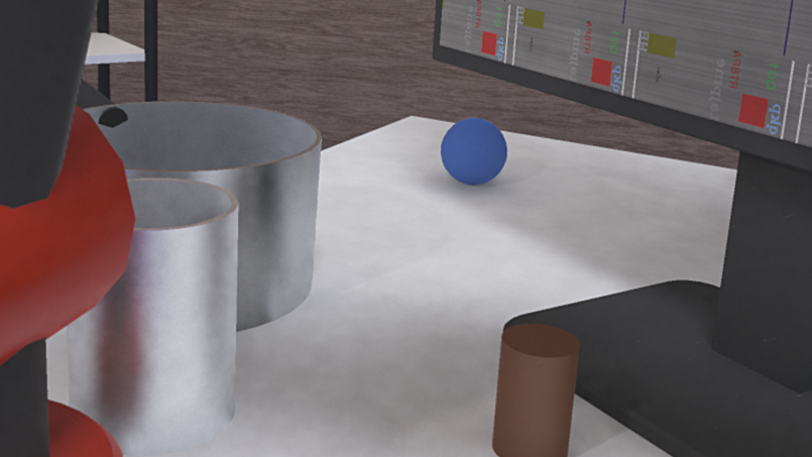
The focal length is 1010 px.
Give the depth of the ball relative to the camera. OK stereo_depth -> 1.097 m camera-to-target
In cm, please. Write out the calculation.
Distance from the camera = 109.7 cm (from the question)
No estimate is needed, so the answer is 109.7 cm.
